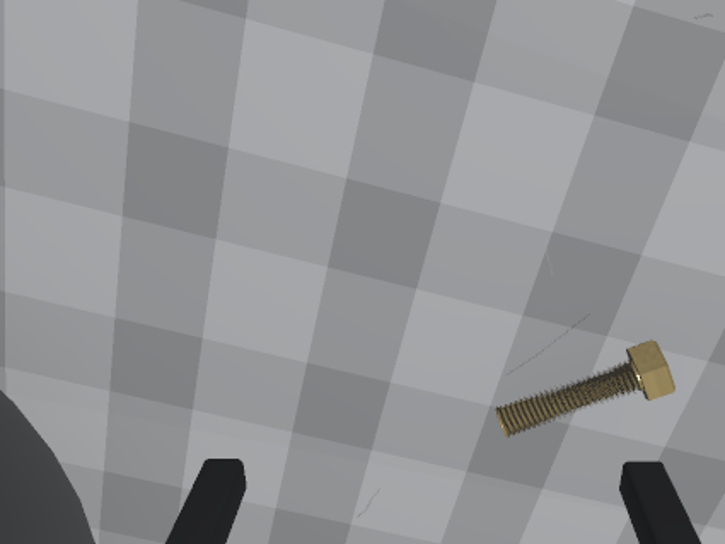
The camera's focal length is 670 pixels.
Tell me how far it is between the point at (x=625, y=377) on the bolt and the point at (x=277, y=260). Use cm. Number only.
8
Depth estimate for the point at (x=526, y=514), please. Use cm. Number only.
17
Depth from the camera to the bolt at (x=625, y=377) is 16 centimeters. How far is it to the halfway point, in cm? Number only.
8
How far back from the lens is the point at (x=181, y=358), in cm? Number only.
18
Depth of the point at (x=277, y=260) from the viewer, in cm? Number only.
17
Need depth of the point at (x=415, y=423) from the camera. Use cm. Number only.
18
